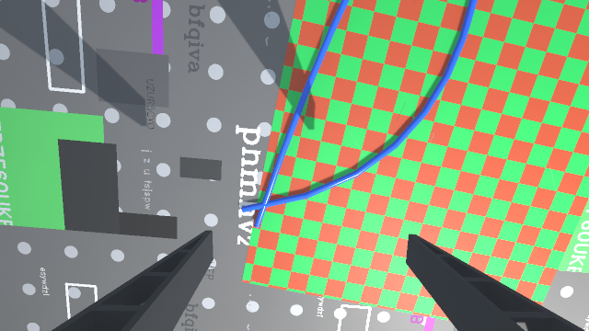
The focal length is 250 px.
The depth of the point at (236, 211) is 21.3 centimetres.
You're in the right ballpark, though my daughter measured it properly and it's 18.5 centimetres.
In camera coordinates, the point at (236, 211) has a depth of 18.5 centimetres.
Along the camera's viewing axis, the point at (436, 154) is 17.7 centimetres out.
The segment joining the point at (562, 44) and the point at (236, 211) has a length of 24.9 centimetres.
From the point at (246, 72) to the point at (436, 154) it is 14.5 centimetres.
